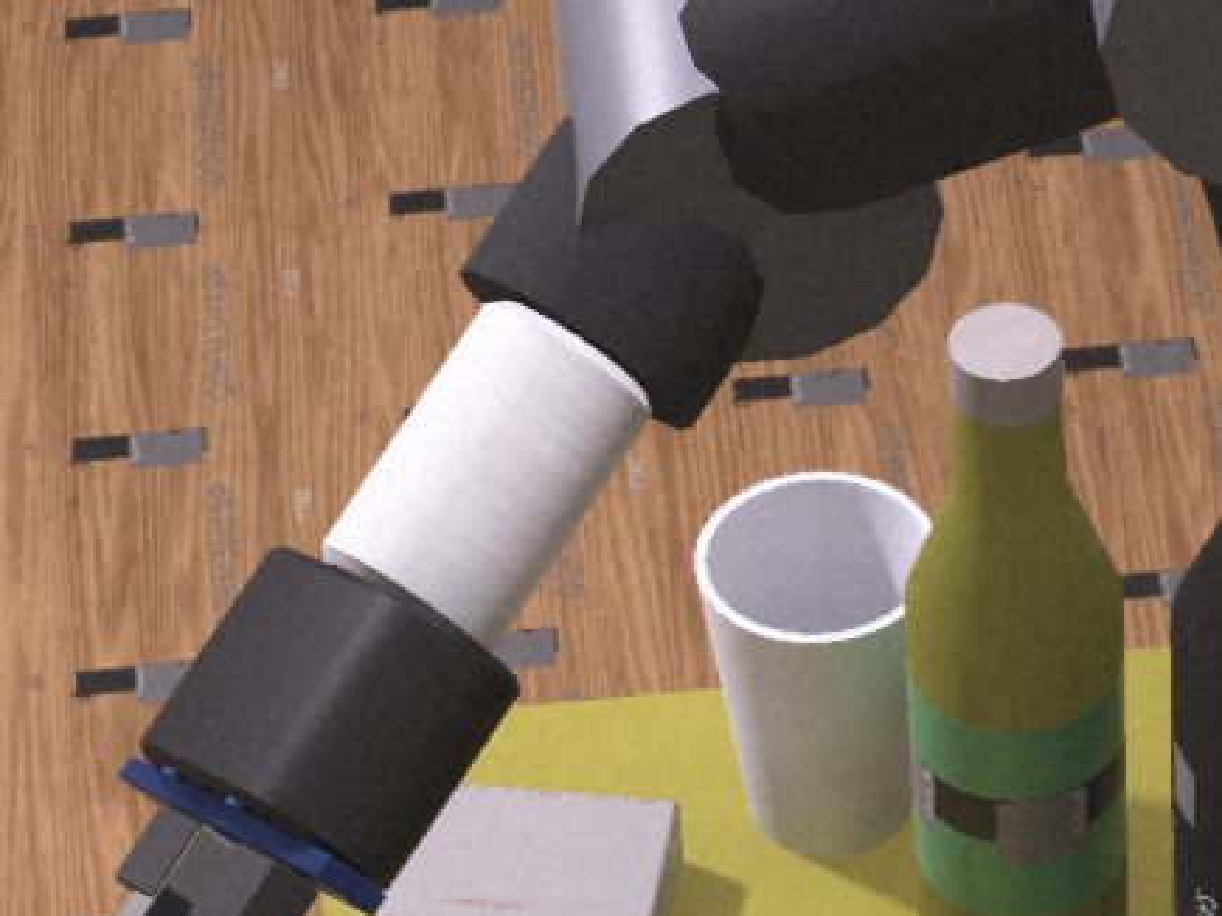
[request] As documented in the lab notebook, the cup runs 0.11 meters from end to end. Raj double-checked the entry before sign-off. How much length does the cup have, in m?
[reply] 0.11
